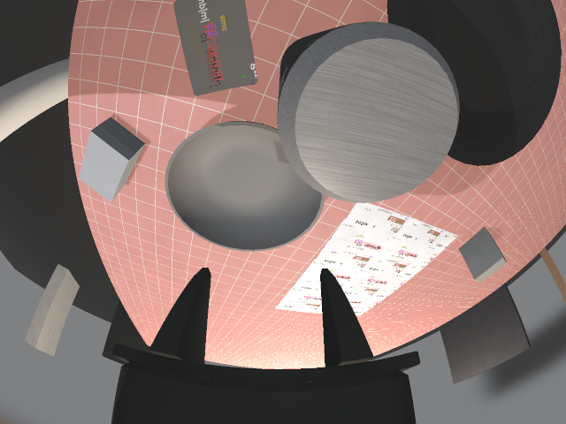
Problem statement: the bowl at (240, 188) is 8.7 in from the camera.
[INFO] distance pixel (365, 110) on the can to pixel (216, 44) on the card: 5.9 in
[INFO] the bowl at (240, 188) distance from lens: 8.7 in
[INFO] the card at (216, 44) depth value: 5.2 in
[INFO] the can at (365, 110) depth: 1.8 in
